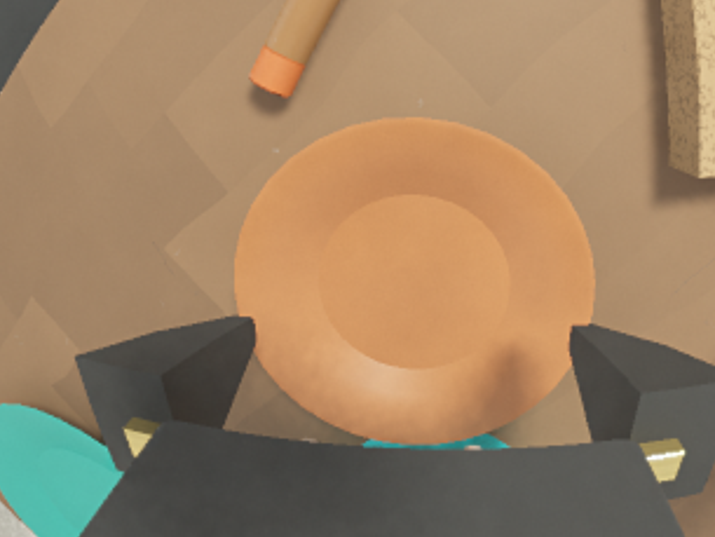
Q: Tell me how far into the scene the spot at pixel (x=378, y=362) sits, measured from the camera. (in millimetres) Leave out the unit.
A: 230
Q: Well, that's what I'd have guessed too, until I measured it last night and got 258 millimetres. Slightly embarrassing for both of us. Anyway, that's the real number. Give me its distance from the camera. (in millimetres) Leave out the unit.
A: 258
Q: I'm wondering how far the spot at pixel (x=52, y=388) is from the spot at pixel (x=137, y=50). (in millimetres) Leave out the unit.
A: 255
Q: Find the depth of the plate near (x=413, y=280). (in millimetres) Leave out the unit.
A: 237
